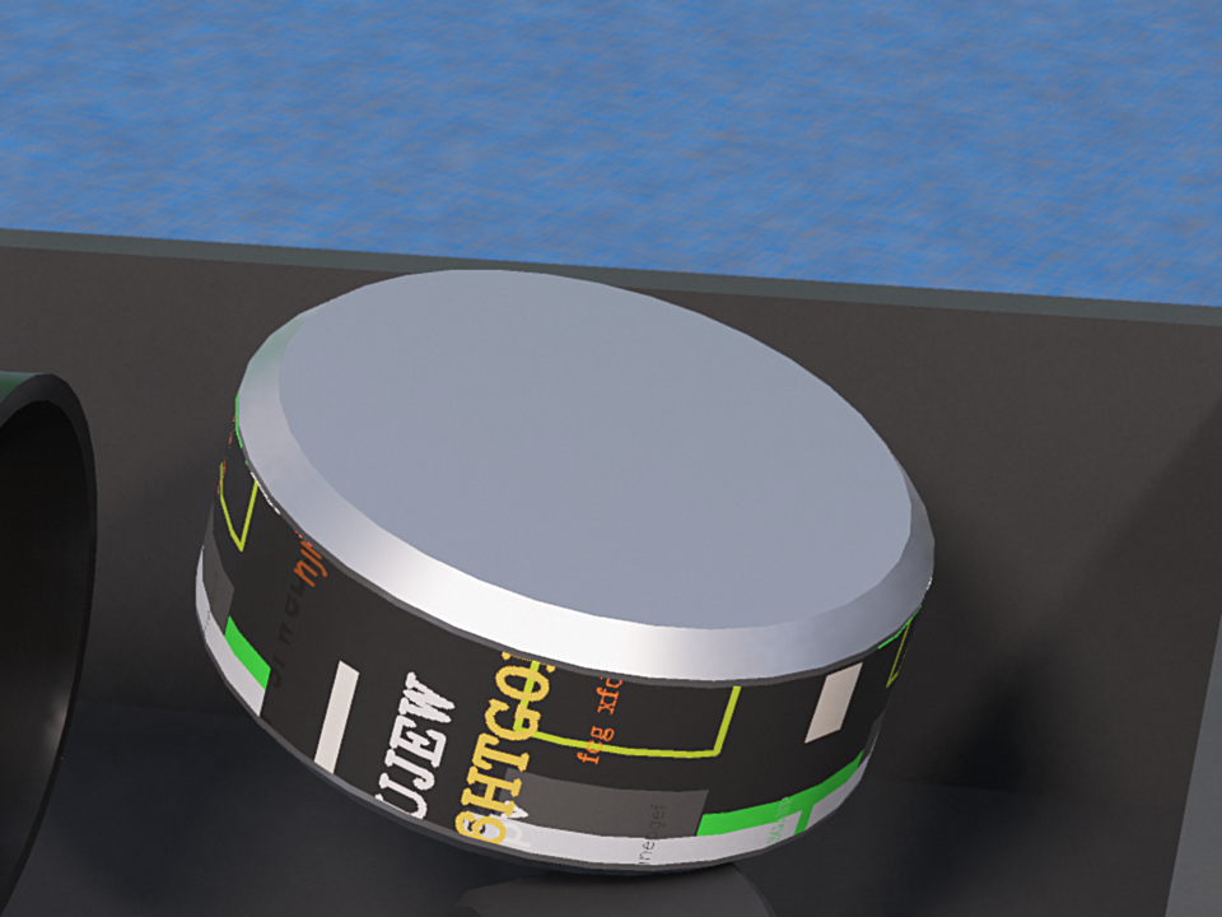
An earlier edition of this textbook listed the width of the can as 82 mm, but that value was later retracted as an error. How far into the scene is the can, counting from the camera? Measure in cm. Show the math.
Real span ≈ 8.2 cm
Opposite edges: (223, 457), (892, 689)
Span in pixels = √((892 - 223)² + (689 - 457)²) = 708 px
Focal length ≈ 3850 px
Distance = focal length · real span / span in pixels = 3850 · 8.2 / 708 = 44.6 cm
